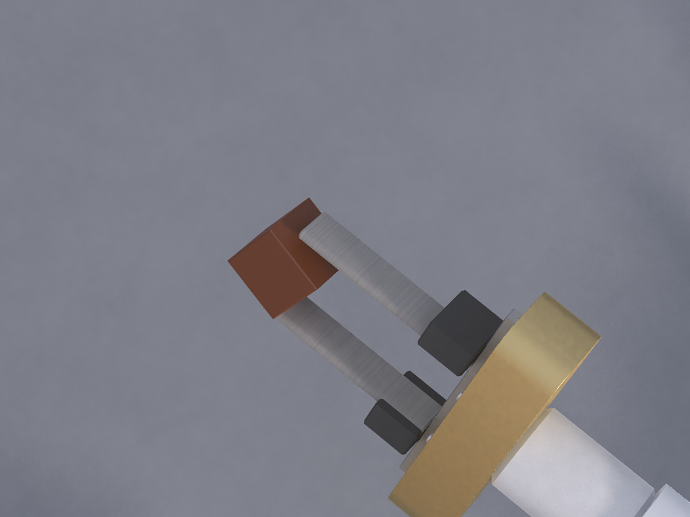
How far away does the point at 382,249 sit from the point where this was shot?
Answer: 137.6 centimeters
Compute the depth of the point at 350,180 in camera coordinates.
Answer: 138.4 centimeters
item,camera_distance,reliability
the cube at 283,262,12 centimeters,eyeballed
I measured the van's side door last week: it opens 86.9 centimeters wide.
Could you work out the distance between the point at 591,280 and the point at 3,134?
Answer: 41.2 centimeters
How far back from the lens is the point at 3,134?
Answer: 138.8 centimeters
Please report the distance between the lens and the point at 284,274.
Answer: 97.7 centimeters
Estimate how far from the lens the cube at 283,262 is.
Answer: 97.4 centimeters
